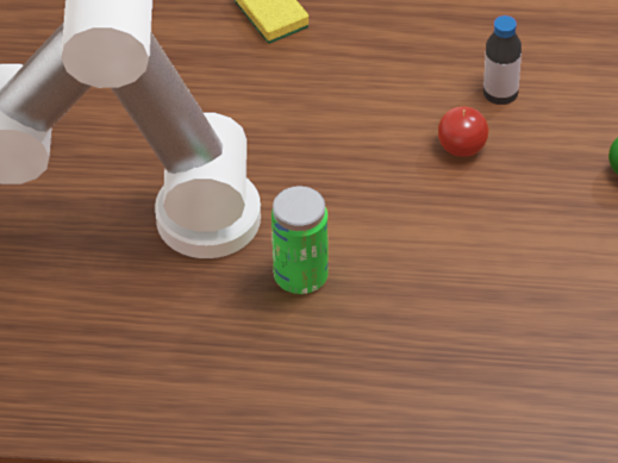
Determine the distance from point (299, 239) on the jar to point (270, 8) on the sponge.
about 0.52 m
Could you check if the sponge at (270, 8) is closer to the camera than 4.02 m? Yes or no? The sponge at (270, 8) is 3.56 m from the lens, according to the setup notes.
yes
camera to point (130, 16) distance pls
about 3 m
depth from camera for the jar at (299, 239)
about 3.16 m
